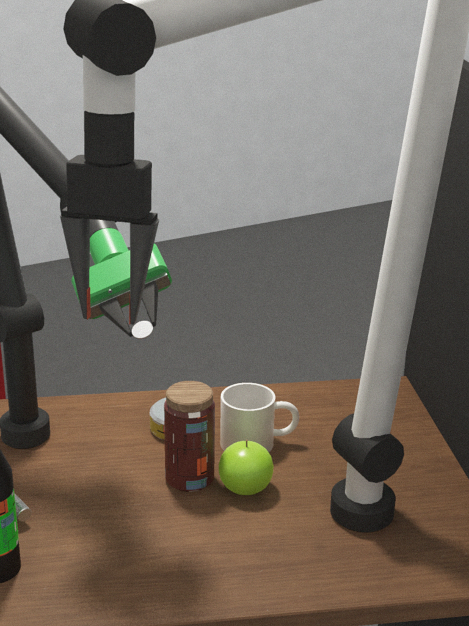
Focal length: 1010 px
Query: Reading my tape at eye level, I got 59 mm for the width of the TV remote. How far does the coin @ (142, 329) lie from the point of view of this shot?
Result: Roughly 1154 mm
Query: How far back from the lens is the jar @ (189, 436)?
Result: Roughly 1331 mm
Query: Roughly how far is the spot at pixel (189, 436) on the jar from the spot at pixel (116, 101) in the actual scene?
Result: Roughly 540 mm
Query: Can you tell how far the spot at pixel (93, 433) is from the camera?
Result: Roughly 1505 mm
